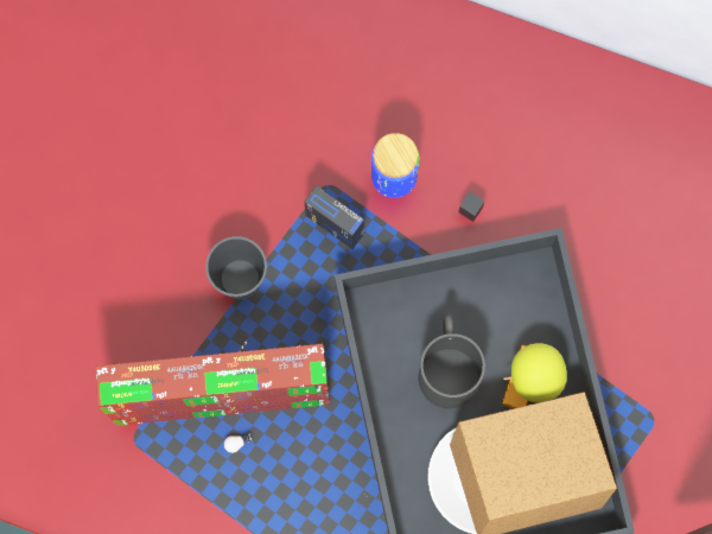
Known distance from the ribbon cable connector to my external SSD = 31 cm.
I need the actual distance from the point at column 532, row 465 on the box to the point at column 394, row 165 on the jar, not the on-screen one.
42 cm.

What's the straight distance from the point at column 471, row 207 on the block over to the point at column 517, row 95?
18 cm.

